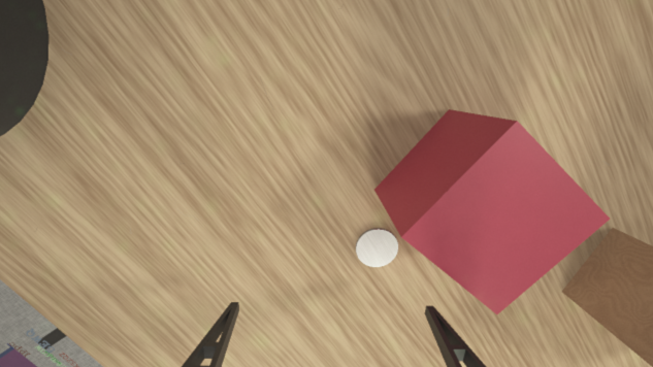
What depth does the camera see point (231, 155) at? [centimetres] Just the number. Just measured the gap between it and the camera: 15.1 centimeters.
15.1

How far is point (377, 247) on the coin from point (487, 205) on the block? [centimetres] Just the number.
7.2

